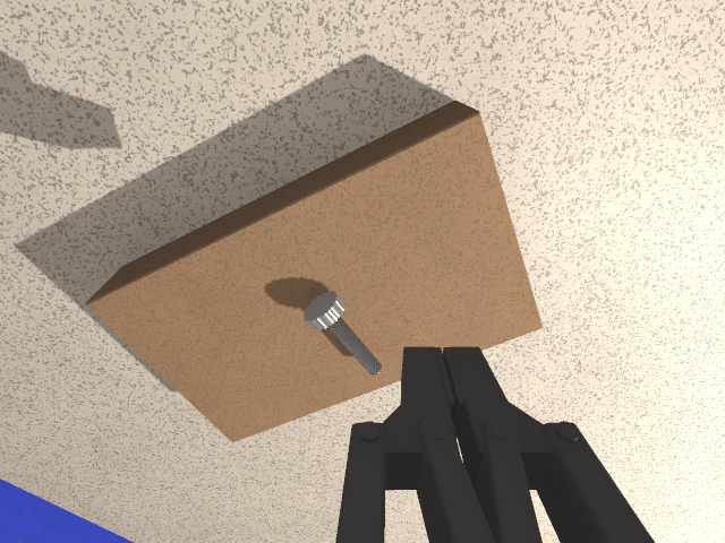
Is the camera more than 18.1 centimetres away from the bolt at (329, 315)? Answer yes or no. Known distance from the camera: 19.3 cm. Yes.
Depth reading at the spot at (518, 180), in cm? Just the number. 22.8
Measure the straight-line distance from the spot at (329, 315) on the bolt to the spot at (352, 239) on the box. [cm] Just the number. 4
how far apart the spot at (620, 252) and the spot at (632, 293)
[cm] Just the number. 3.9
